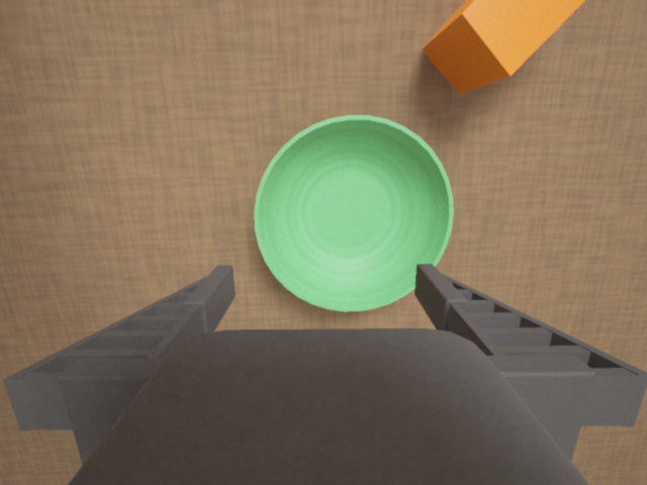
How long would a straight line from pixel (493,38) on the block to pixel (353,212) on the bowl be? 15.1 centimetres
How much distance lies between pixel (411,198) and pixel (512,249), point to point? 11.6 centimetres
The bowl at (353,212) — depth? 28.2 centimetres
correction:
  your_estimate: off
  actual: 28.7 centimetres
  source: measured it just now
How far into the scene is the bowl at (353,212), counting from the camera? 28.7 centimetres
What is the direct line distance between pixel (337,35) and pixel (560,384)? 27 centimetres
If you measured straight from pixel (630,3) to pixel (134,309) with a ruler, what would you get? 49.5 centimetres
